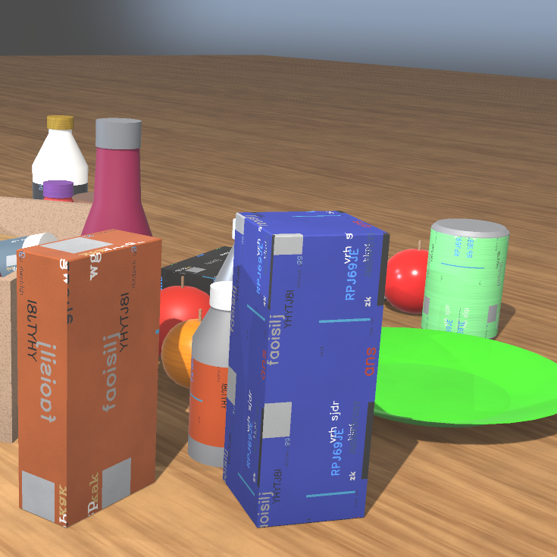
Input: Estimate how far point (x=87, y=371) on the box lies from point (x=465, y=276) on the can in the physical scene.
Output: Approximately 50.8 centimetres.
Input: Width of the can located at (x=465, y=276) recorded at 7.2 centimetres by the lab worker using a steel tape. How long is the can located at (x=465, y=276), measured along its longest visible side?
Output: Approximately 11 centimetres.
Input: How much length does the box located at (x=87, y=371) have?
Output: Approximately 17.2 centimetres.
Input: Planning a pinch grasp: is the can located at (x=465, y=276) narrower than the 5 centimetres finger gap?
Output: No.
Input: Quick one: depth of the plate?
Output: Approximately 91.3 centimetres.
